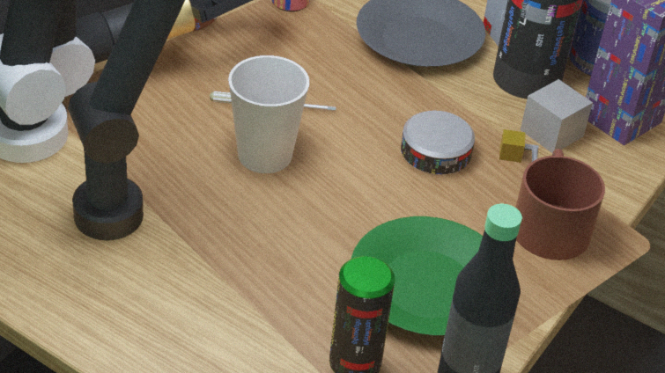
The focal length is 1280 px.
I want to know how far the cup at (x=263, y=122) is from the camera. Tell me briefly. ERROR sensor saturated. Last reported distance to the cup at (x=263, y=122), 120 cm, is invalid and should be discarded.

The cup at (x=263, y=122) has a depth from the camera of 143.4 cm.

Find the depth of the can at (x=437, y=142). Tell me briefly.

The distance between the lens and the can at (x=437, y=142) is 151 cm.

